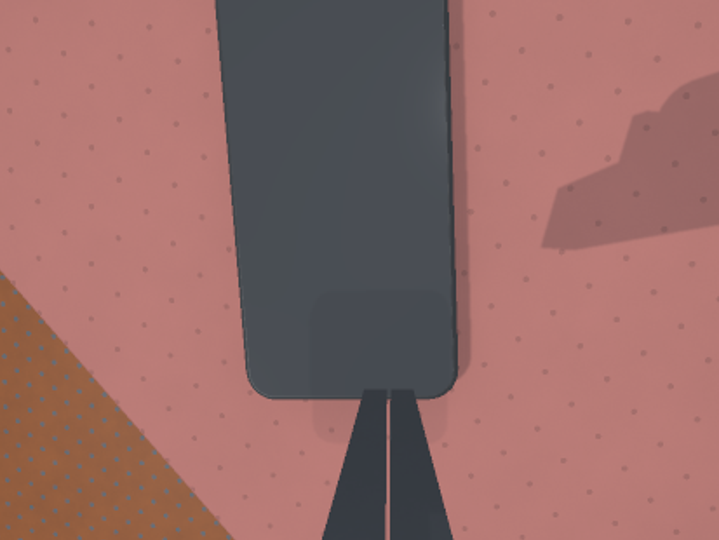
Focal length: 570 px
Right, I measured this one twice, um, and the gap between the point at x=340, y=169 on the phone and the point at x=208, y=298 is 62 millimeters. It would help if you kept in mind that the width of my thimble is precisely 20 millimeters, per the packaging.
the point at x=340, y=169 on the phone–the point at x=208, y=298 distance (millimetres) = 62
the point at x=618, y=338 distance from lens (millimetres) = 168
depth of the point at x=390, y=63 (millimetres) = 163
